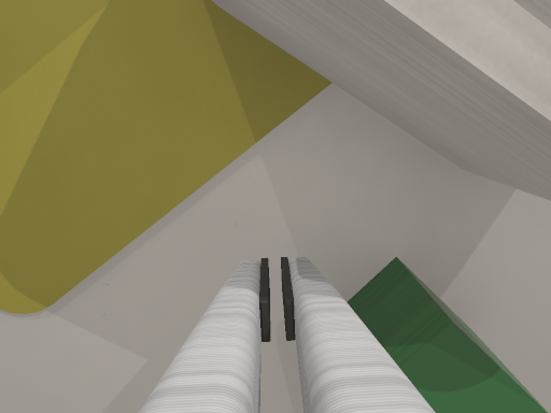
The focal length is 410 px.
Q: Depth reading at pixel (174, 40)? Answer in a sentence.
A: Pixel (174, 40) sits 11.9 centimetres from the camera.
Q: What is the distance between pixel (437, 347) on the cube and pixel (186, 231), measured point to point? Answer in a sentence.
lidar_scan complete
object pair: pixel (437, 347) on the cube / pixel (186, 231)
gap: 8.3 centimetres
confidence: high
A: Measured in 3D, the distance from pixel (437, 347) on the cube to pixel (186, 231) is 8.3 centimetres.
